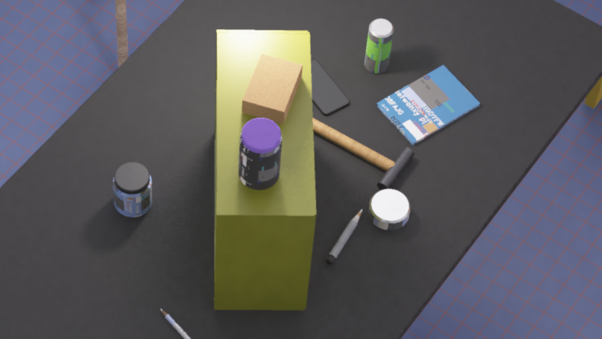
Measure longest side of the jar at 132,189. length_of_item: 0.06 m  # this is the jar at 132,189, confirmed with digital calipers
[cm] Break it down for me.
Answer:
Physical span ≈ 6.0 cm, as given
So the length is 6.0 cm.
